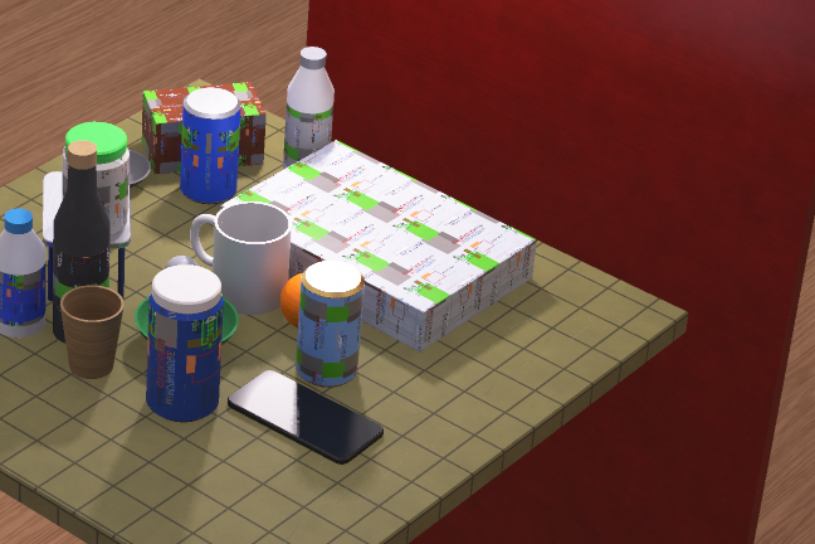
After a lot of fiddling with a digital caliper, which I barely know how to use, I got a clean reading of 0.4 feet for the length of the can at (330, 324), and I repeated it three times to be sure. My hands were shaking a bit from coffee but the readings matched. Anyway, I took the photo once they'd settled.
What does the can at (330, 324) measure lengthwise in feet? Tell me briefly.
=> 0.4 feet end to end.
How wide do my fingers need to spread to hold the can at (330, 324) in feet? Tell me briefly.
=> 0.2 feet wide.
